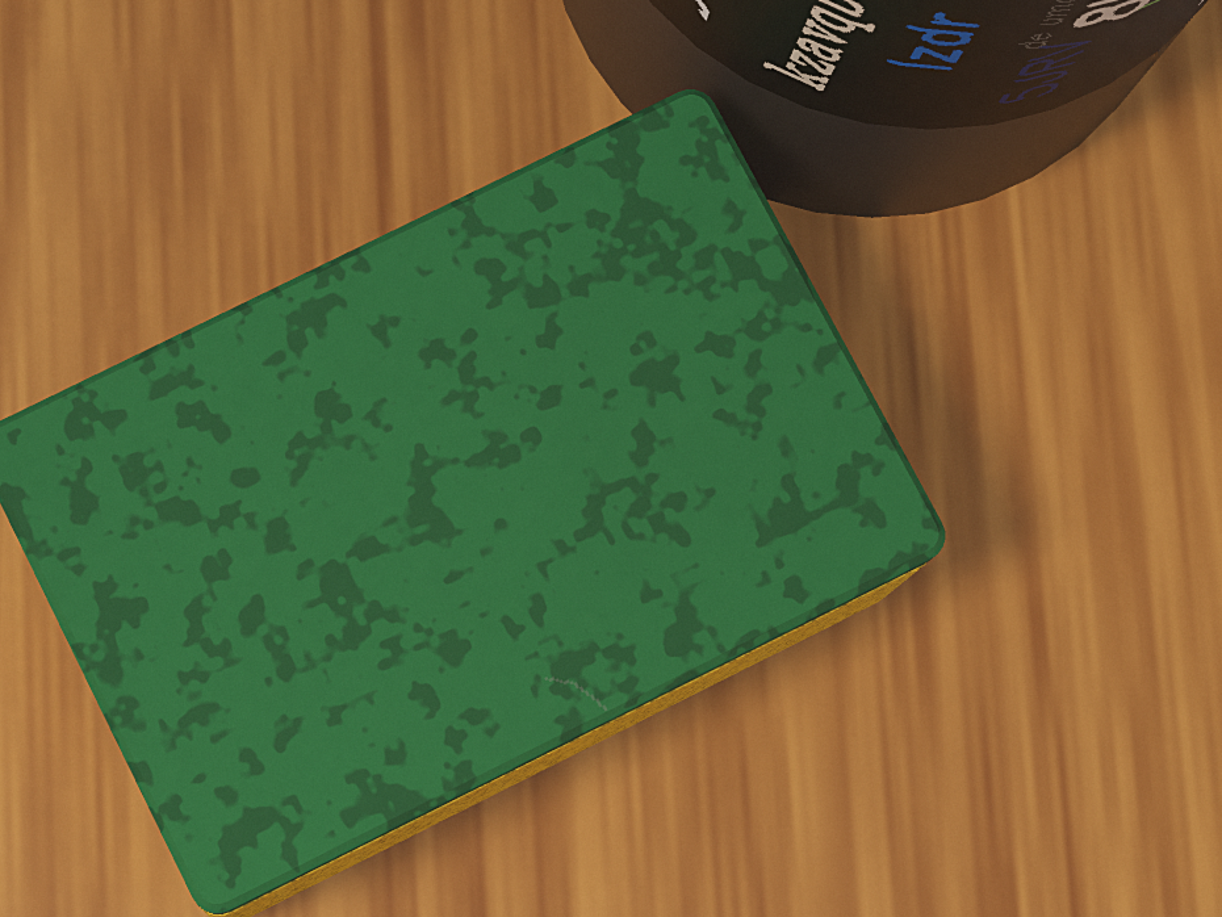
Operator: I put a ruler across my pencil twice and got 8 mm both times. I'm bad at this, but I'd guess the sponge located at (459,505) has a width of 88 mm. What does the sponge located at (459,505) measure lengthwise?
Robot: Approx. 100 mm
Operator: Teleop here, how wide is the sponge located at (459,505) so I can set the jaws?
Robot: Approx. 67 mm
